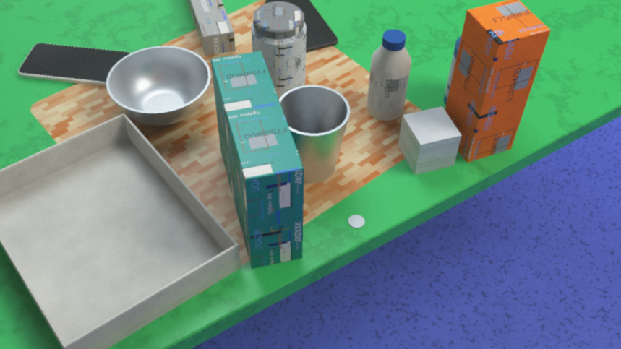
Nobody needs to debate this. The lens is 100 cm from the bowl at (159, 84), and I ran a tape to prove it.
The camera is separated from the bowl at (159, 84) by 100 cm.
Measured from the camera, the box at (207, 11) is 107.3 cm away.
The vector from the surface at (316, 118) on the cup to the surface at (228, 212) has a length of 16.4 cm.
